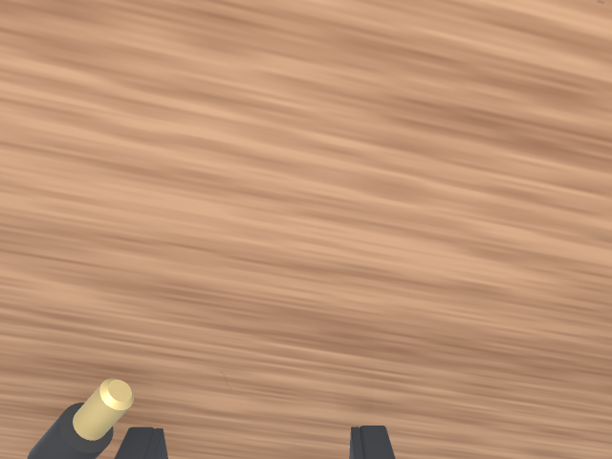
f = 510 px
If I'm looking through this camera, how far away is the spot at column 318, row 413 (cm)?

~12.6 centimeters

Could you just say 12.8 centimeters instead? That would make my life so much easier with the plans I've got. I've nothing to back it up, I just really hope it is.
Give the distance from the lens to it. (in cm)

~12.6 centimeters

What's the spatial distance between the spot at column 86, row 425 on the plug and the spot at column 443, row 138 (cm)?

~9.6 centimeters

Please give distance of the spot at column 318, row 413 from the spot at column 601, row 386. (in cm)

~6.9 centimeters

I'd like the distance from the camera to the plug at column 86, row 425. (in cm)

~11.1 centimeters

